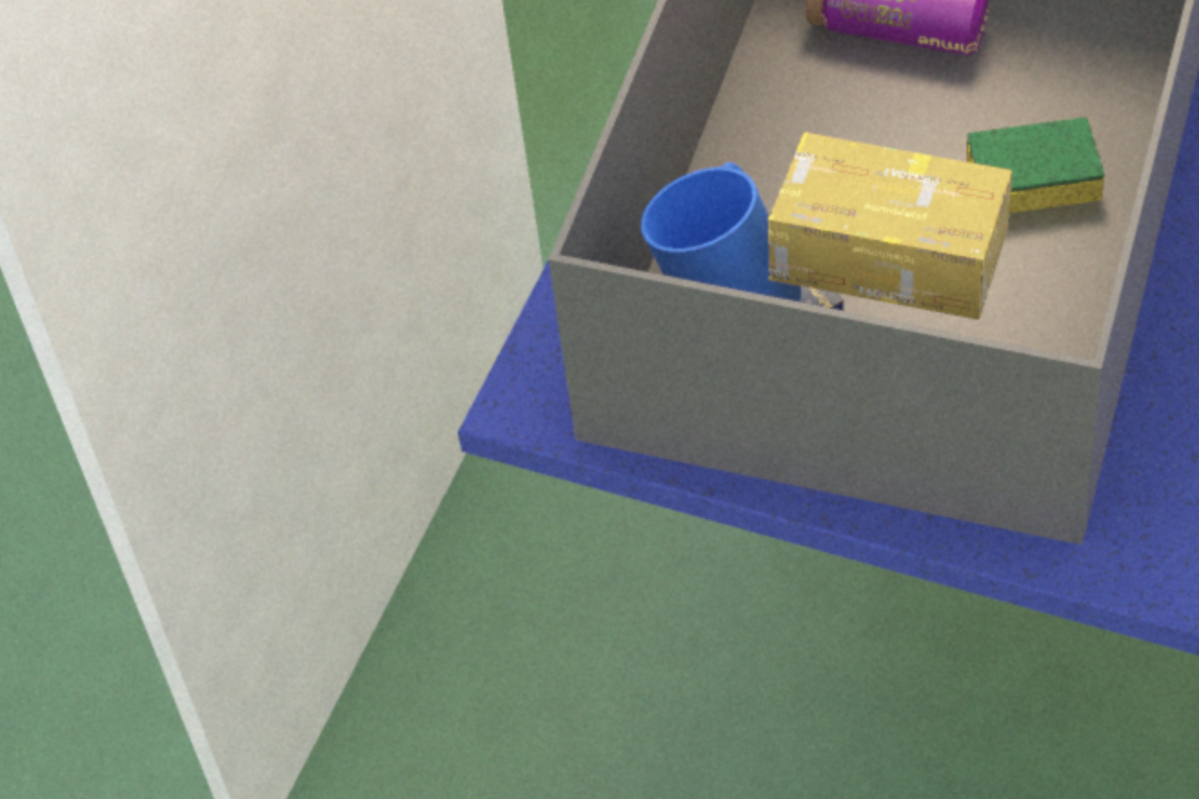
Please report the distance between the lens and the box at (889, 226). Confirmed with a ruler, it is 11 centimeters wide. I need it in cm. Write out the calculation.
Actual size: about 11.0 cm (from the question)
Opposite edges: (874, 298), (902, 152)
Size in the image = sqrt((902 - 874)^2 + (298 - 152)^2) = 149 px
Focal length: about 2710 px
Distance = focal length * actual size / size in the image = 2710 * 11.0 / 149 = 200.1 cm
